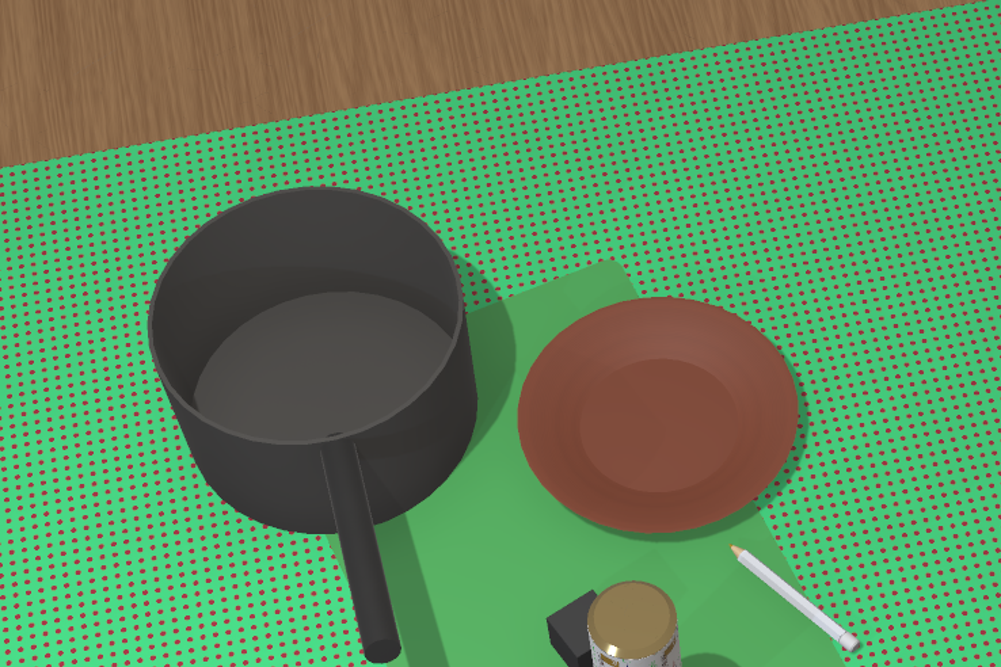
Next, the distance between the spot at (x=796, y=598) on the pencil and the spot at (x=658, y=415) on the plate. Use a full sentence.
As the crow flies, the spot at (x=796, y=598) on the pencil to the spot at (x=658, y=415) on the plate is 17 cm.
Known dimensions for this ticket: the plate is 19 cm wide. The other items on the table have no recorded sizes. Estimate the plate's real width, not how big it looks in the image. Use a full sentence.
The span of the plate from edge to edge is 19 cm.
